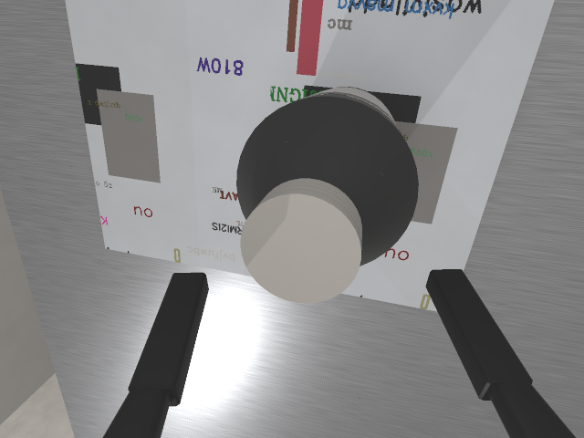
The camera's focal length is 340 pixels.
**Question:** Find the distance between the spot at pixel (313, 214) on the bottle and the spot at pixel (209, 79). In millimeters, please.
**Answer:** That's roughly 182 millimeters.

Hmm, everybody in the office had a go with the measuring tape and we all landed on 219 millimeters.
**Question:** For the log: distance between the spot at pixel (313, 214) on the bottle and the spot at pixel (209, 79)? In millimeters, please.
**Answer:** The stated value is 219 millimeters.

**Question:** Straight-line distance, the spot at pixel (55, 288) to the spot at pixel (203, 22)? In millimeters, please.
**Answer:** I get 348 millimeters.

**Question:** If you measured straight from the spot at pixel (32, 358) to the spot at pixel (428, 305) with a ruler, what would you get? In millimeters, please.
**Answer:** Straight line: 835 millimeters.

